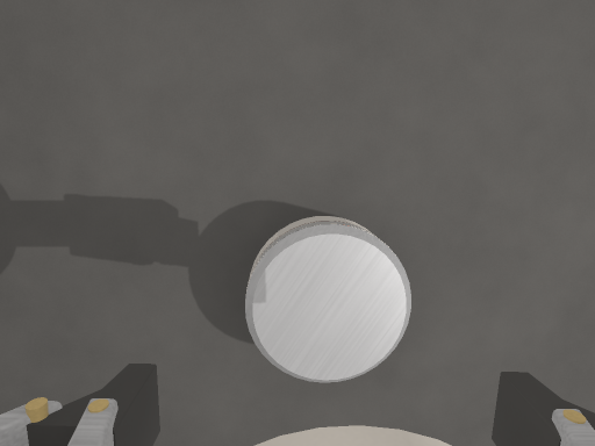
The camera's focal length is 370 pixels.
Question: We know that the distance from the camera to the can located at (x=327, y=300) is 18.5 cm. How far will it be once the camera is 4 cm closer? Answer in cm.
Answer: 14.5

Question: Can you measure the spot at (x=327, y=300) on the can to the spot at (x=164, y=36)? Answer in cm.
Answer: 15.8

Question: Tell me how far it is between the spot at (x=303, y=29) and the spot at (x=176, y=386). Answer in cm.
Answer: 21.6

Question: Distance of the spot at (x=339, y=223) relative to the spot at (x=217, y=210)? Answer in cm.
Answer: 7

